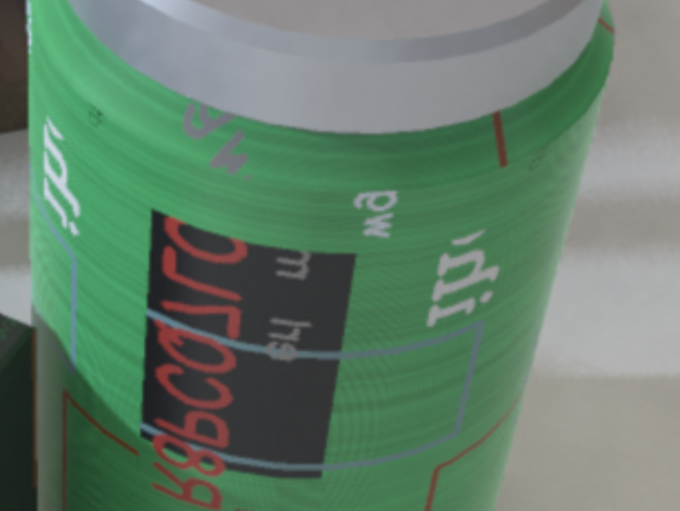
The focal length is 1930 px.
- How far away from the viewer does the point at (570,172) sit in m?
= 0.27
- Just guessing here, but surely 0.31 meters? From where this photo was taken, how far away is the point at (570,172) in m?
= 0.27
